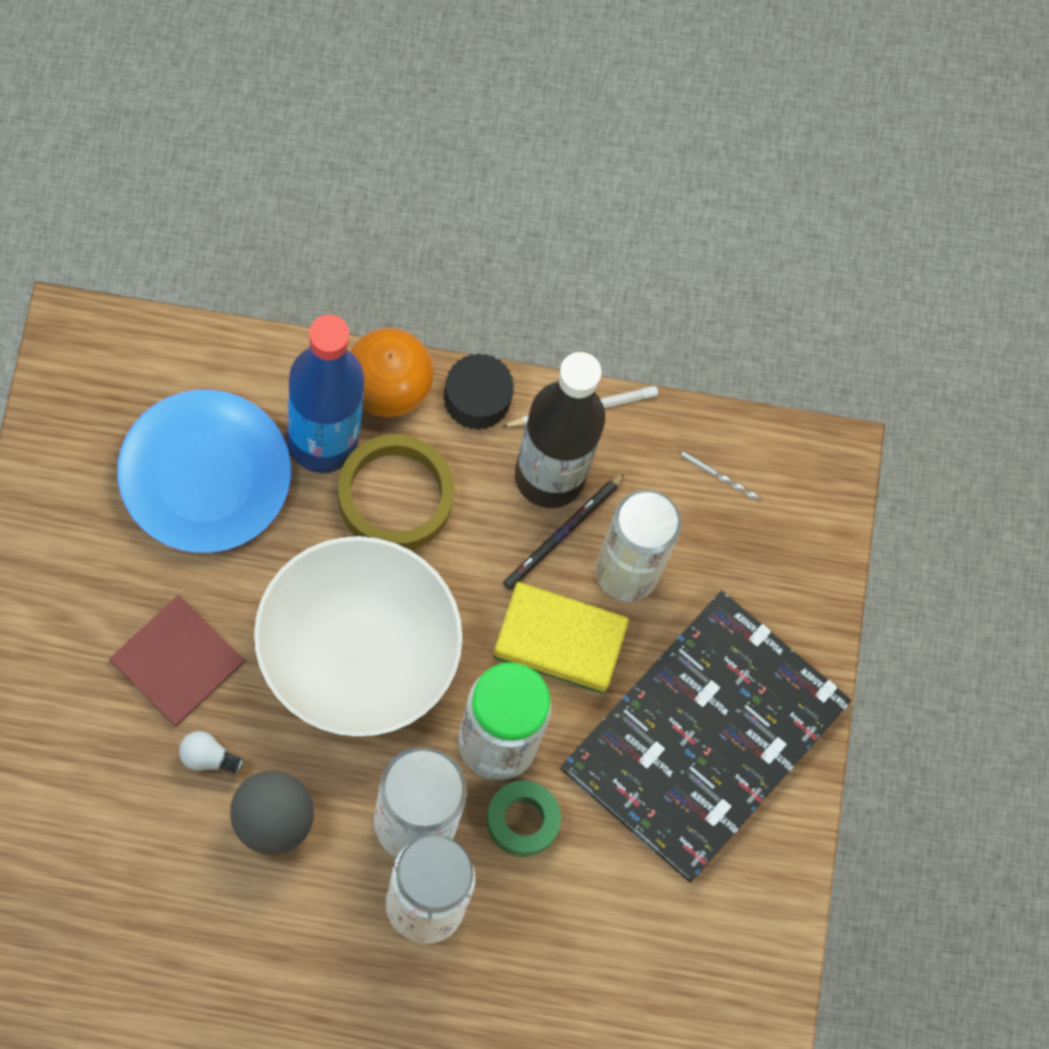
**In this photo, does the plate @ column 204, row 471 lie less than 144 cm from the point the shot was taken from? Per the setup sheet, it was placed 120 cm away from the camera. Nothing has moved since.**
Yes

